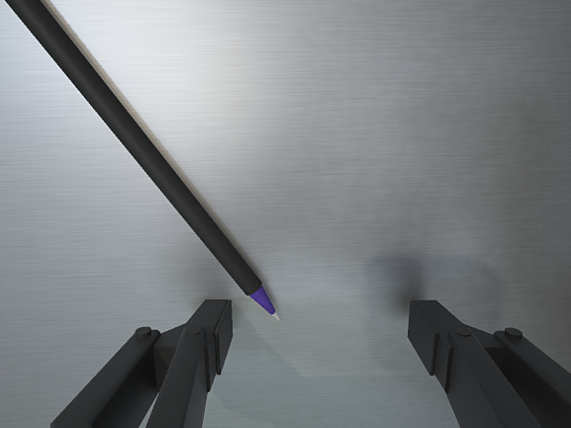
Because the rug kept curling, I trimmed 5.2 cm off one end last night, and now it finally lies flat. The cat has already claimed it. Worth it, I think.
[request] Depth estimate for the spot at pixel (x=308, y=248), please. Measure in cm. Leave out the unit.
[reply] 12.8
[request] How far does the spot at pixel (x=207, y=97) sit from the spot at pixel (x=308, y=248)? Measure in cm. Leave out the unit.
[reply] 6.2
